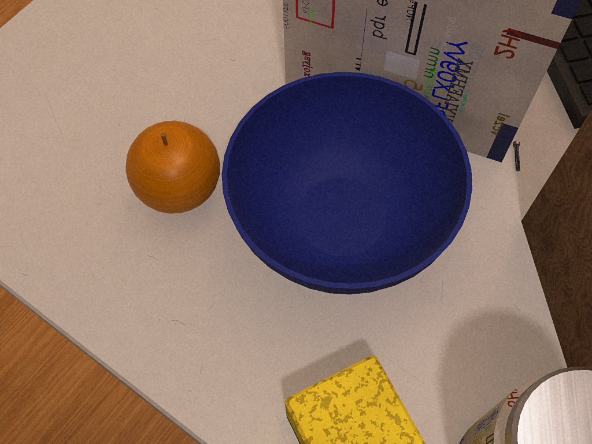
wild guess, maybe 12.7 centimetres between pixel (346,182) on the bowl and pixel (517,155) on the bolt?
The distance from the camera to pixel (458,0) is 37.2 centimetres.
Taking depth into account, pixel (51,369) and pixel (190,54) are 81.7 centimetres apart.
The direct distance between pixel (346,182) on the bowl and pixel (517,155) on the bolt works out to 12 centimetres.
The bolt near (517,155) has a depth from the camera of 47.9 centimetres.
